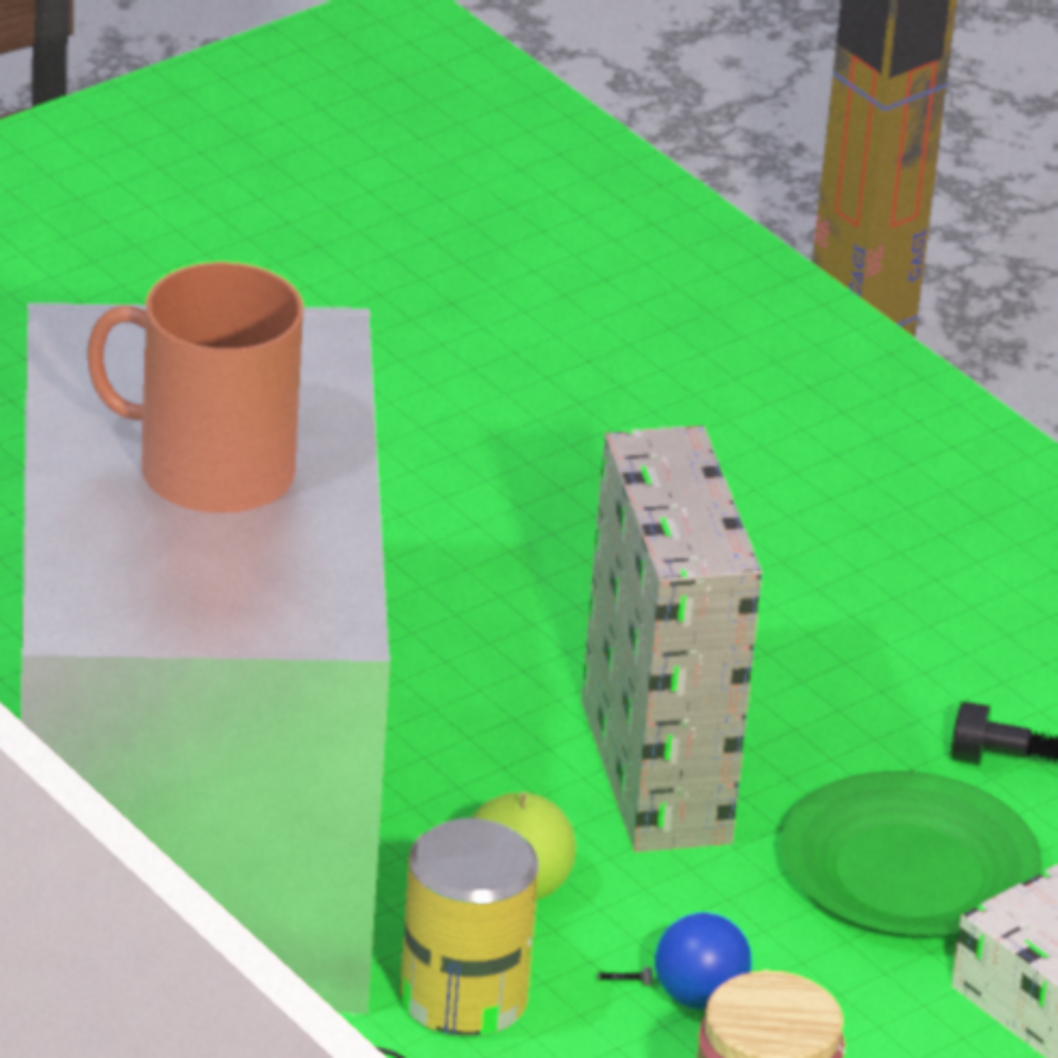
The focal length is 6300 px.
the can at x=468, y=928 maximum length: 0.4 ft
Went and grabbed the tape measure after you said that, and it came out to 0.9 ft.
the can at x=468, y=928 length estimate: 0.9 ft
